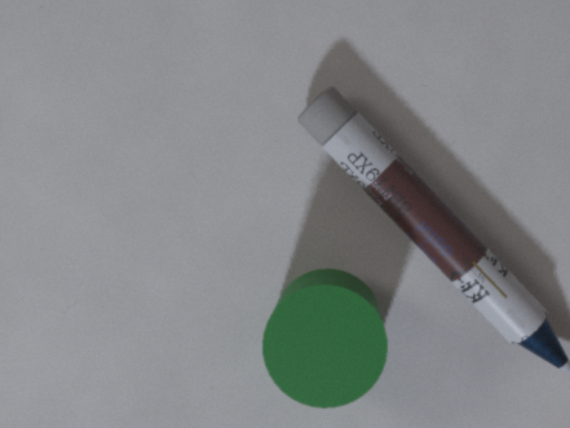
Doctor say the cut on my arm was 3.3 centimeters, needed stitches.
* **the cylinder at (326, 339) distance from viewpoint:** 24.4 centimeters
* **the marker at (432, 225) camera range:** 26.1 centimeters
